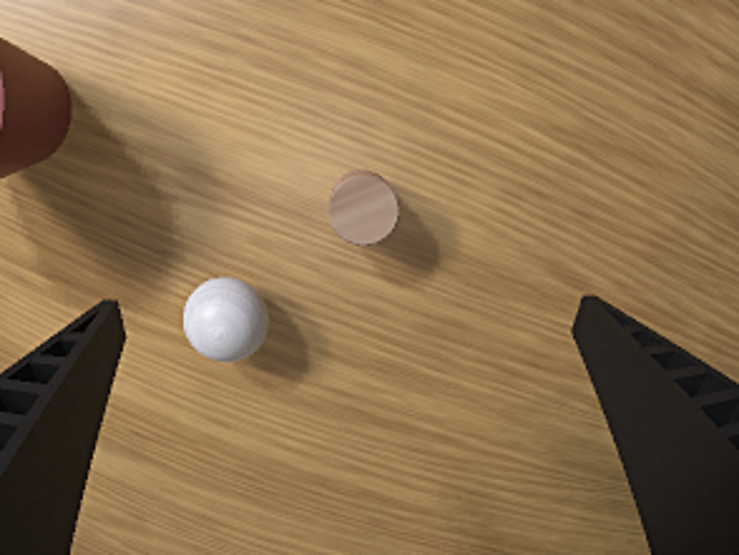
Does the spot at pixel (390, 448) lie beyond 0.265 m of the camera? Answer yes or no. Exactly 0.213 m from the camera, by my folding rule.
No.
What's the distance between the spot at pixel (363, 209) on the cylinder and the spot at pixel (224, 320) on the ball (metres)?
0.056
